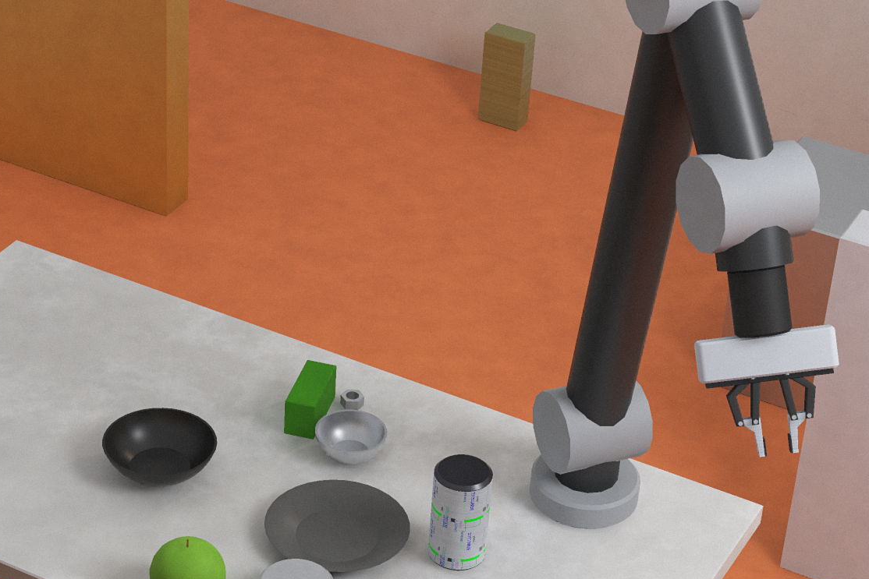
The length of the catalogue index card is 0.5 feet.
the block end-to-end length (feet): 0.3
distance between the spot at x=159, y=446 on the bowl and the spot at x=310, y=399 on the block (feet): 0.6
